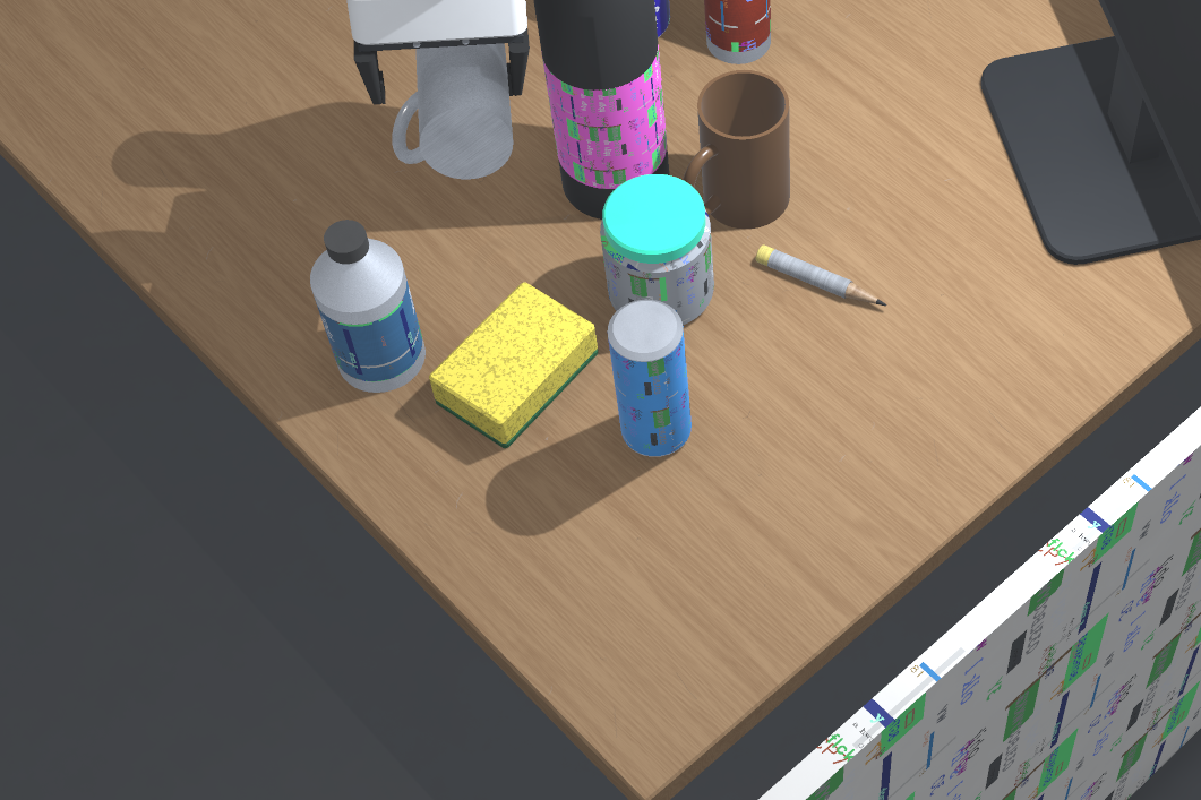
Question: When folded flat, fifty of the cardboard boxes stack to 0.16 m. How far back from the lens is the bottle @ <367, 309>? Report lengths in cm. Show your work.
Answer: Real size: about 6.6 cm
Edge pixels: (322, 319), (409, 292)
Apparent size = sqrt((409 - 322)^2 + (319 - 292)^2) = 91 px
Focal length: about 2070 px
Distance from the camera = focal length * real size / apparent size = 2070 * 6.6 / 91 = 150.1 cm
